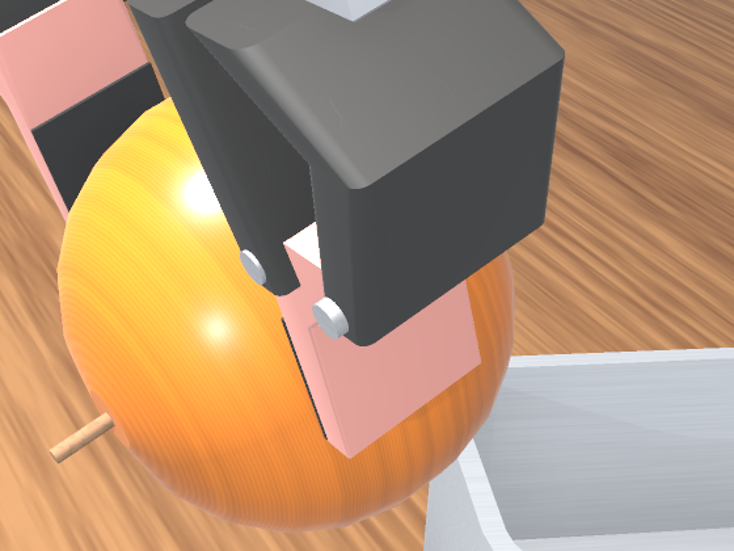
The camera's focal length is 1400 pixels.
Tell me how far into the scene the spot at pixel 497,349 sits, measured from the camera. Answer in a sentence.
It's 209 millimetres away.
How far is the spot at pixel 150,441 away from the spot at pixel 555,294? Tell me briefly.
356 millimetres or so.
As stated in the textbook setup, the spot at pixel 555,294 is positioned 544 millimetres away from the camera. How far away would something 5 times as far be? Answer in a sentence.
That comes to 2720 millimetres.
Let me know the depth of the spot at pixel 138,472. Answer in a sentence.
The depth is 434 millimetres.
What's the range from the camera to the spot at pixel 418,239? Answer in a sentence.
The depth is 143 millimetres.
